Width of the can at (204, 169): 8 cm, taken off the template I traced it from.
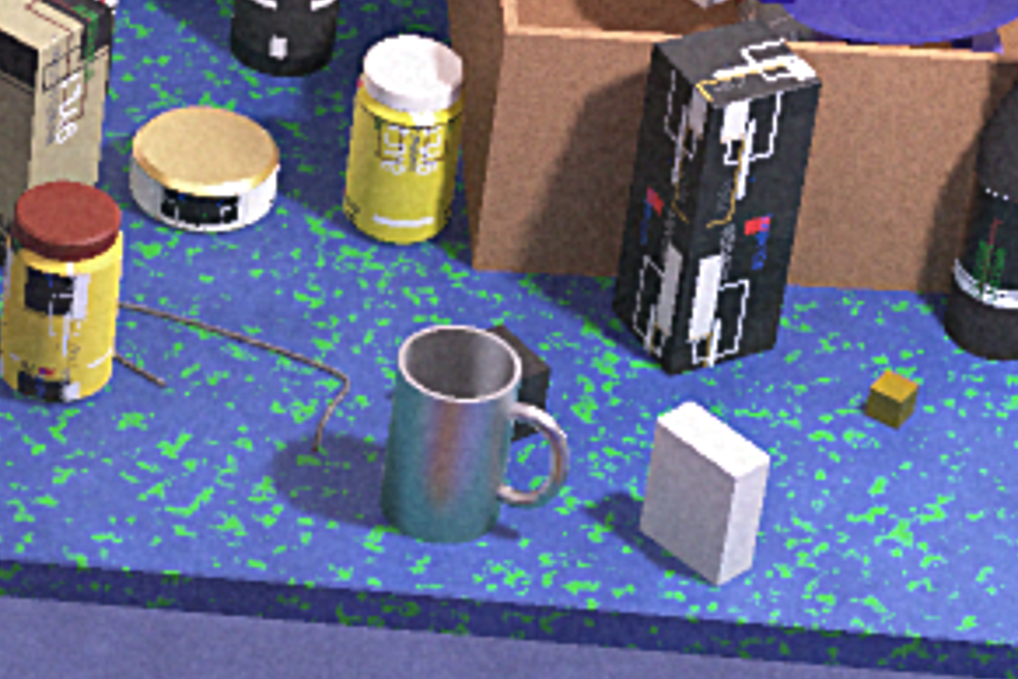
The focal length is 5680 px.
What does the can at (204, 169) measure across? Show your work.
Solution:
True size = 8.0 cm (as stated)
So the width is 8.0 cm.
